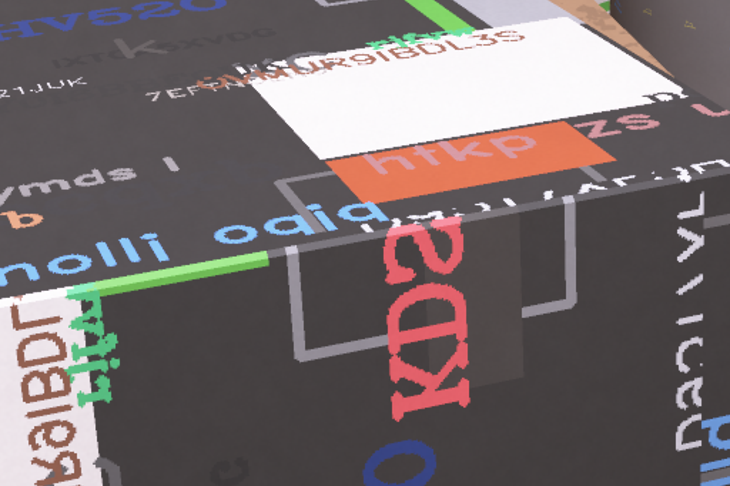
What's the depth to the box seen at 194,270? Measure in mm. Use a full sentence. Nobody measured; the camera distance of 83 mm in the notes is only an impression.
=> The z-distance from the camera to the box seen at 194,270 is 254 mm.
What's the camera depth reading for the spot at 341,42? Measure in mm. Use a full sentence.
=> The distance from the camera to the spot at 341,42 is 341 mm.
